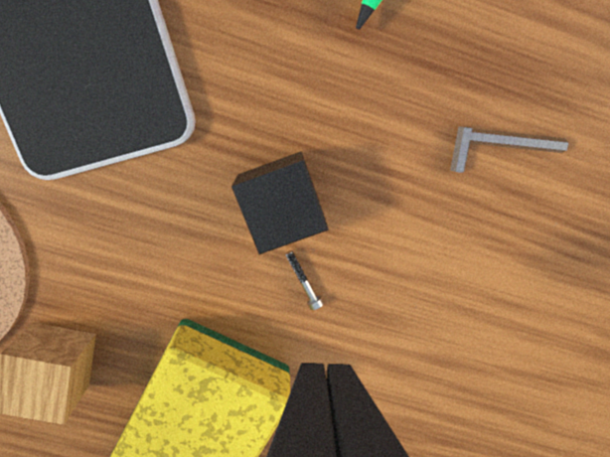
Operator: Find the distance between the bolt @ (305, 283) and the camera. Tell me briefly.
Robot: The camera depth at the bolt @ (305, 283) is 23 cm.
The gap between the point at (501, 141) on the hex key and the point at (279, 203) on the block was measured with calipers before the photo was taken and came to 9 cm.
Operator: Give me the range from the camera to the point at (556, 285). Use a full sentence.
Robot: The camera sees the point at (556, 285) at a depth of 22 cm.
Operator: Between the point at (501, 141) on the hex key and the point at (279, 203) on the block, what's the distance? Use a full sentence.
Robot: The Euclidean distance from the point at (501, 141) on the hex key to the point at (279, 203) on the block measures 9 cm.
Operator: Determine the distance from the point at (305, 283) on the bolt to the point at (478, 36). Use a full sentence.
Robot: The 3D distance between the point at (305, 283) on the bolt and the point at (478, 36) comes to 12 cm.
